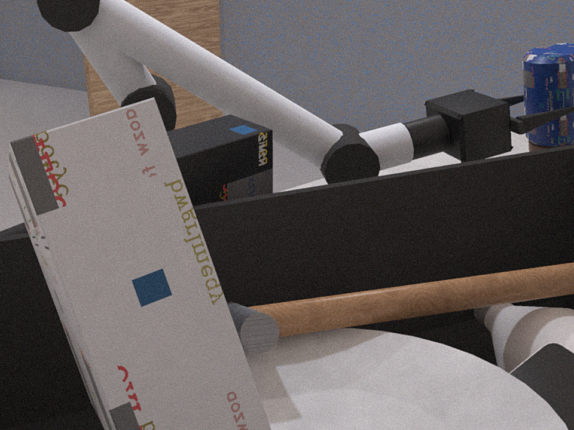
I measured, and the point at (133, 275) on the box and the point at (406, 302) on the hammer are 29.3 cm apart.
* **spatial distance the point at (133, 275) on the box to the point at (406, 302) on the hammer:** 29.3 cm
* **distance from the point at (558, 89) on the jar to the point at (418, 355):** 40.5 cm
